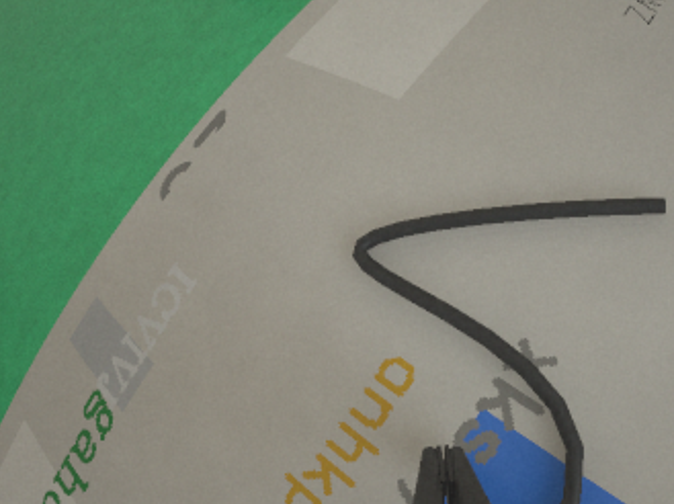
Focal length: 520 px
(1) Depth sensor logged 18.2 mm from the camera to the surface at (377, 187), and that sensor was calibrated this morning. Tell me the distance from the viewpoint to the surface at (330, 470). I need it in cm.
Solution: Approx. 14.9 cm
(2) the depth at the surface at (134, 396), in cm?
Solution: Approx. 18.7 cm
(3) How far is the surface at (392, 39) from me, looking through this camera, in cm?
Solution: Approx. 21.1 cm
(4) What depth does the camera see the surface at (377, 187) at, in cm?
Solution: It looks closer to 18.2 cm, so I'd double-check that 18.2 mm.
